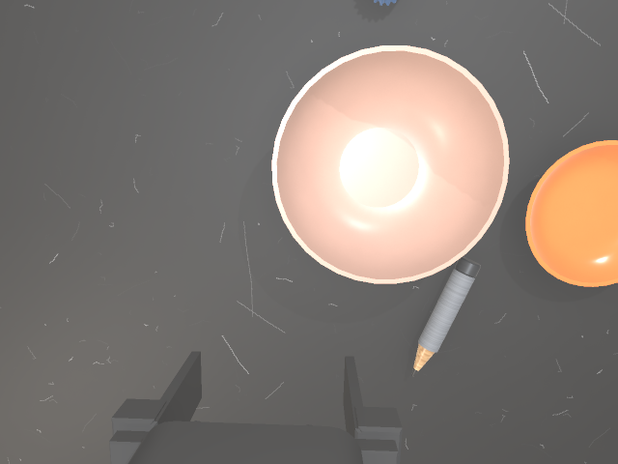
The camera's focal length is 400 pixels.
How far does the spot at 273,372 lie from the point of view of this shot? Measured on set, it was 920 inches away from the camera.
That 920 inches doesn't fit this picture. I'd estimate 12.7 inches.
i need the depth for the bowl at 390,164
Approximately 11.1 inches
